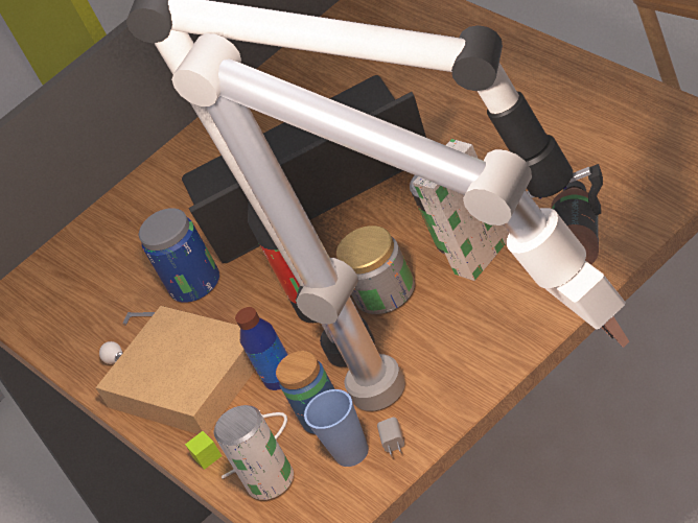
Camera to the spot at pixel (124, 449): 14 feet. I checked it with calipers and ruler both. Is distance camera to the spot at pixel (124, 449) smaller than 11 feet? No
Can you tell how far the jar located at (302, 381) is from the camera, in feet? 10.7 feet
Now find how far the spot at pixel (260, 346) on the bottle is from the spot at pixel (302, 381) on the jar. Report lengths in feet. 0.5 feet
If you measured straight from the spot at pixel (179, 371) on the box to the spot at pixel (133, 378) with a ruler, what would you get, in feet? 0.3 feet
